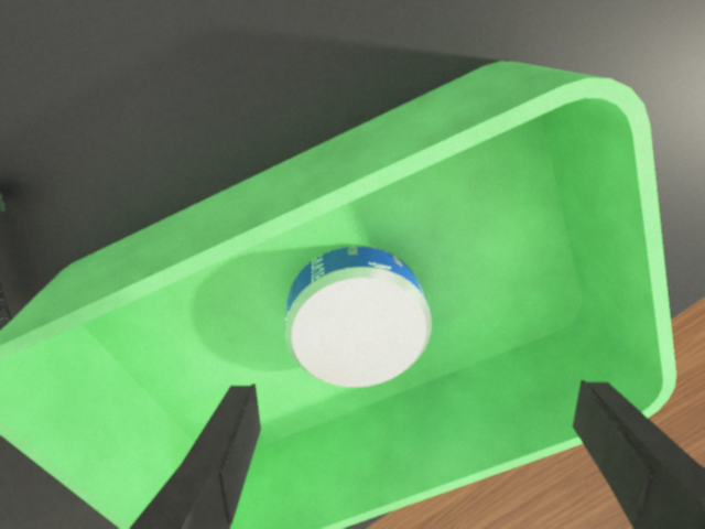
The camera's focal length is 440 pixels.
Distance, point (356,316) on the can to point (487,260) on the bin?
approximately 3.7 inches

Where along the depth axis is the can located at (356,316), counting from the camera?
approximately 9.7 inches

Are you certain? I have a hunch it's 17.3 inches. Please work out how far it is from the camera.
approximately 9.7 inches

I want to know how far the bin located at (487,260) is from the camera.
approximately 10.9 inches

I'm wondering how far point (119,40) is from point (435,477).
approximately 11.1 inches

